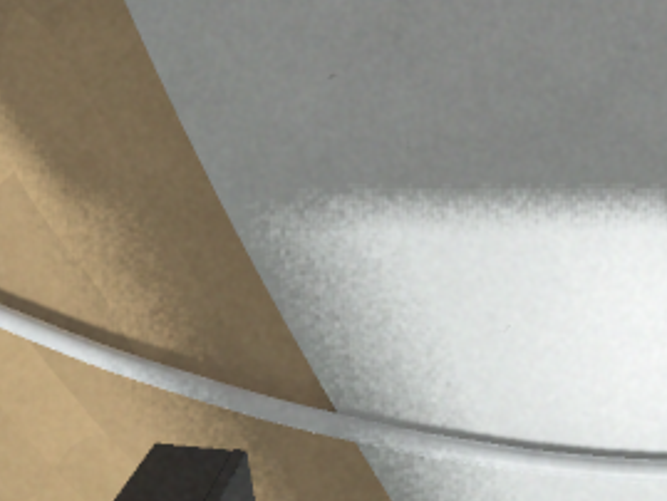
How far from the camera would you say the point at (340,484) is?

20.7 centimetres

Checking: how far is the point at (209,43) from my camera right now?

17.6 centimetres

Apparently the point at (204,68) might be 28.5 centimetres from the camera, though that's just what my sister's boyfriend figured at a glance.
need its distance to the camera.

17.8 centimetres

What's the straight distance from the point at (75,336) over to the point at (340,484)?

8.2 centimetres

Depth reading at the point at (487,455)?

18.6 centimetres

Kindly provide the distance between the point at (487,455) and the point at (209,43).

12.1 centimetres

